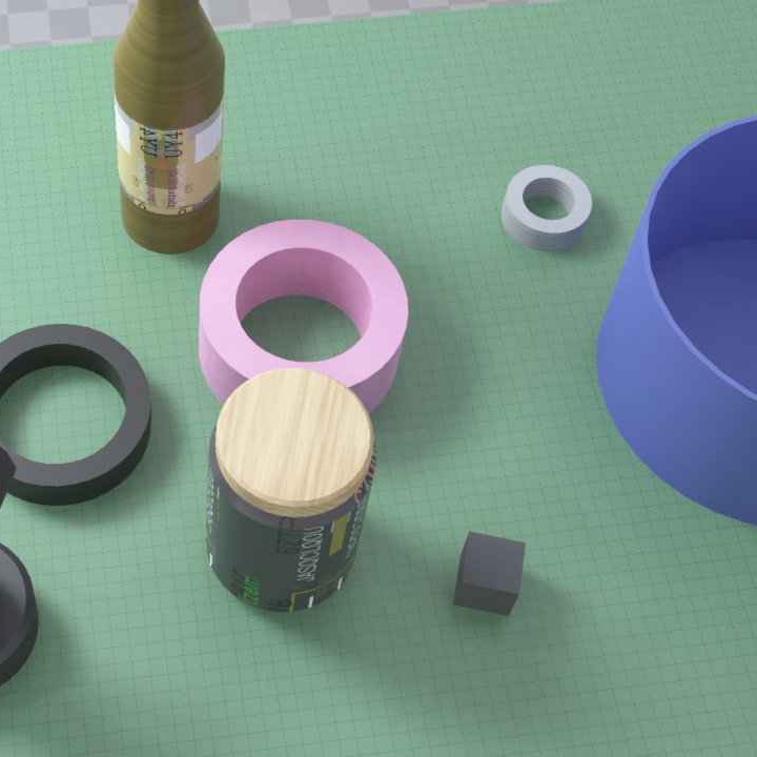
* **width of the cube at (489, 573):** 3 cm.
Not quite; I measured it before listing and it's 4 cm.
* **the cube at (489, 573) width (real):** 4 cm.
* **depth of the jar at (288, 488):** 90 cm.
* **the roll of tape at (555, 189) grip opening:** 6 cm.
